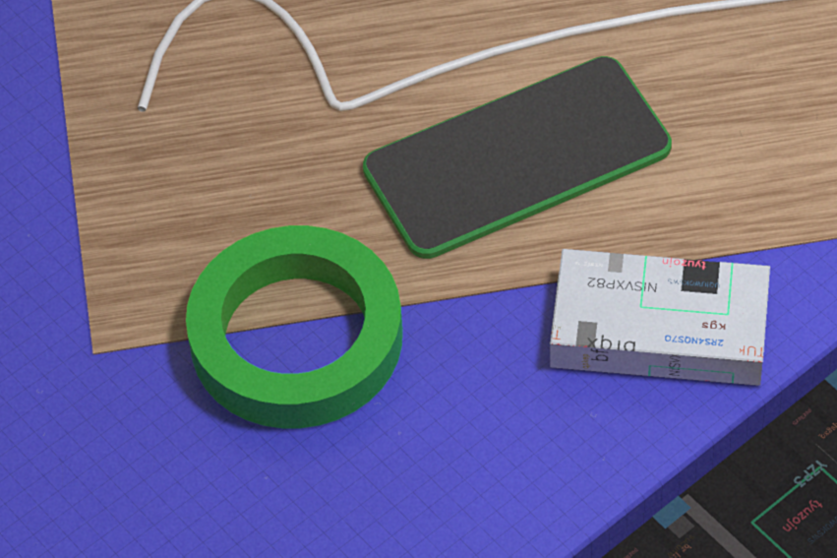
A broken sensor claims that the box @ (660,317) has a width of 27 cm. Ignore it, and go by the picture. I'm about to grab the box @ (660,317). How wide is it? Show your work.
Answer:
Distance ≈ 163.2 cm
Edge pixels: (654, 375), (664, 256)
Apparent size = √((664 − 654)² + (375 − 256)²) = 119 px
Focal length ≈ 3100 px
Real size = distance × apparent size ÷ focal length = 163.2 × 119 ÷ 3100 = 6.3 cm
